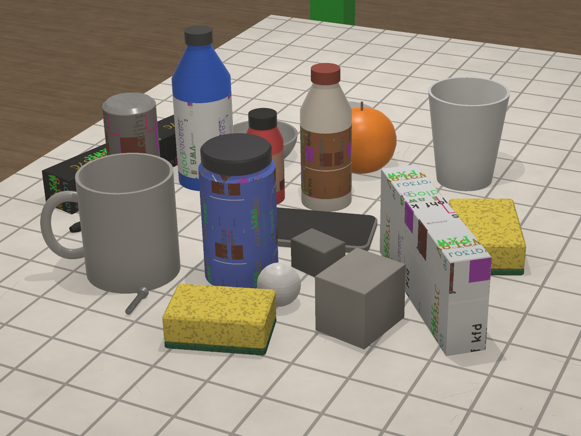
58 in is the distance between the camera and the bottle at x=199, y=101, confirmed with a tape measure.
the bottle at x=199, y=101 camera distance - 58 in
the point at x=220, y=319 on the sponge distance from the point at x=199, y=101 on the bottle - 15.4 in
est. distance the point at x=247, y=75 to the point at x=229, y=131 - 16.5 in
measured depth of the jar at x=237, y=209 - 48.8 in
